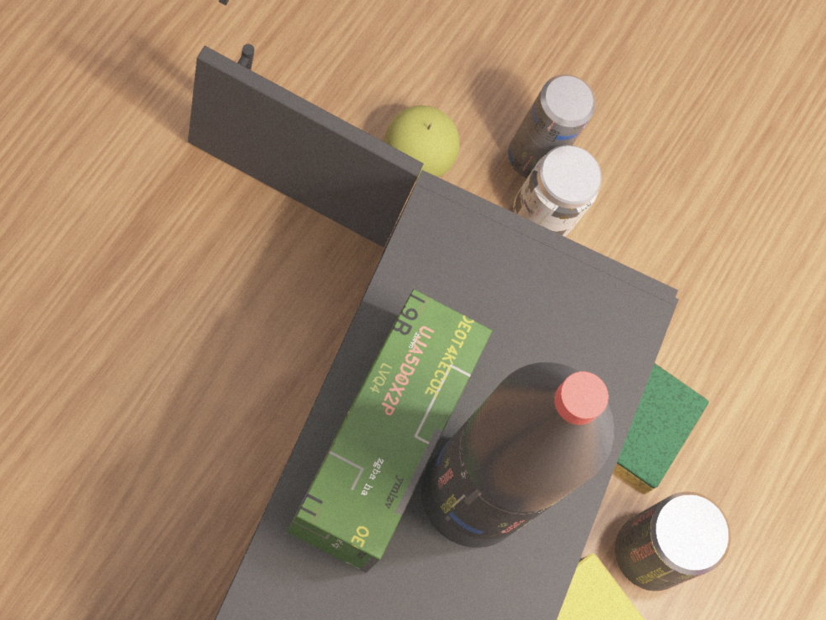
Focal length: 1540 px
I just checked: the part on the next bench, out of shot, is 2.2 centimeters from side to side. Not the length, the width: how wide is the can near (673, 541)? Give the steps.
Depth ≈ 134.1 cm
Edge pixels: (653, 504), (691, 579)
Span in the image = √((691 - 653)² + (579 - 504)²) = 84 px
Real span = depth × span in the image / focal length = 134.1 × 84 / 1540 = 7.3 cm
